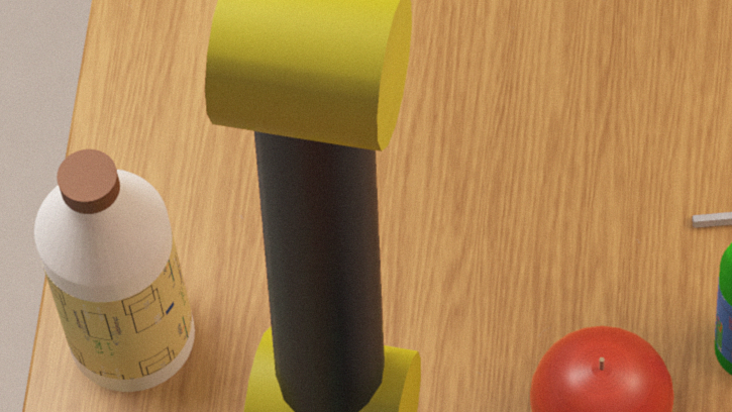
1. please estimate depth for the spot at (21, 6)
2.66 m
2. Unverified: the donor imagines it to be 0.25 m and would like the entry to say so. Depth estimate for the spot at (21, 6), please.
2.66 m
